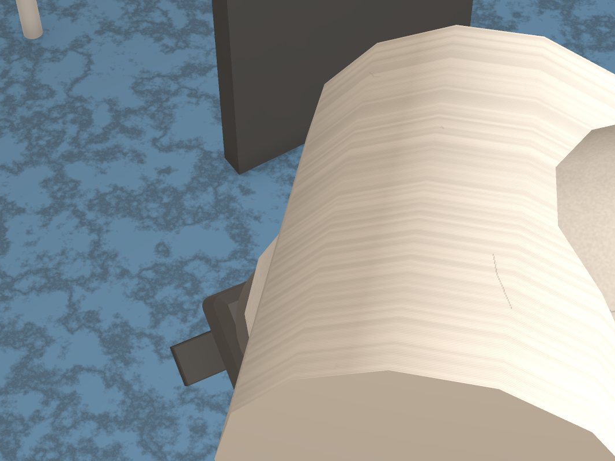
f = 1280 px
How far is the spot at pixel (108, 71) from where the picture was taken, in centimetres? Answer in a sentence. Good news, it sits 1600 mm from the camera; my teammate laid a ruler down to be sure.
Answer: The camera sees the spot at pixel (108, 71) at a depth of 160 centimetres.
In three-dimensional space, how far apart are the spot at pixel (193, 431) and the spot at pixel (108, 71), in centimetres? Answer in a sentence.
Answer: Measured point to point, the spot at pixel (193, 431) and the spot at pixel (108, 71) are 53.9 centimetres apart.
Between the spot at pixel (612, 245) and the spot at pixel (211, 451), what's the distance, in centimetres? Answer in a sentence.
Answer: The 3D distance between the spot at pixel (612, 245) and the spot at pixel (211, 451) comes to 101.6 centimetres.
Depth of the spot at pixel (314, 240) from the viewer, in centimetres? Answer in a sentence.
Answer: Along the camera's viewing axis, the spot at pixel (314, 240) is 27.9 centimetres out.
